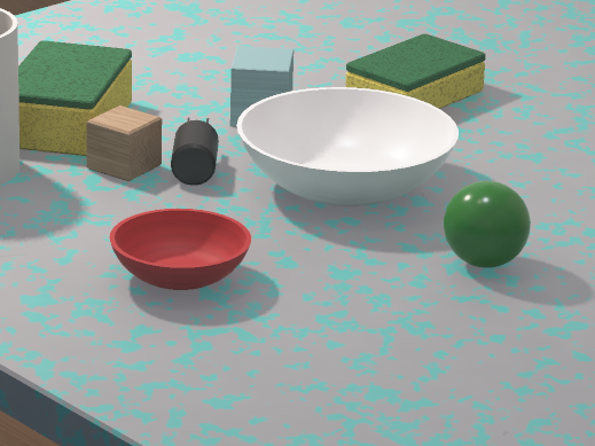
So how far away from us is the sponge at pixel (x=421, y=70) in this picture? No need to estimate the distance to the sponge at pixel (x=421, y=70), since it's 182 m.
Roughly 182 centimetres. The 182 m figure must have the wrong number or unit.
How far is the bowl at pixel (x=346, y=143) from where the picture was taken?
Approximately 175 centimetres
